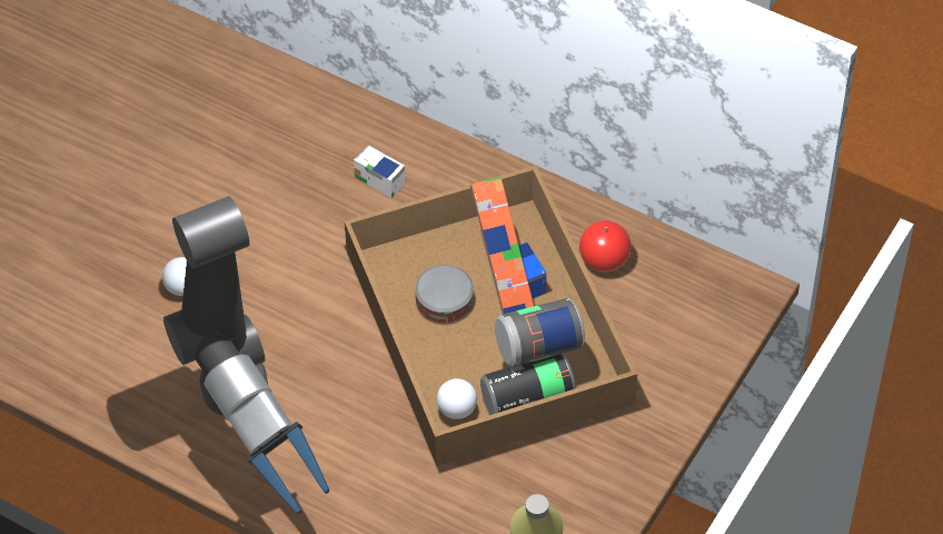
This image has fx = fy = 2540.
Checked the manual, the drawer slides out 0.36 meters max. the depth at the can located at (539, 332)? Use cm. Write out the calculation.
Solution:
Real size: about 12.3 cm
Opposite edges: (497, 342), (582, 321)
Size in the image = sqrt((582 - 497)^2 + (342 - 321)^2) = 88 px
Depth = focal length * real size / size in the image = 2540 * 12.3 / 88 = 355.0 cm
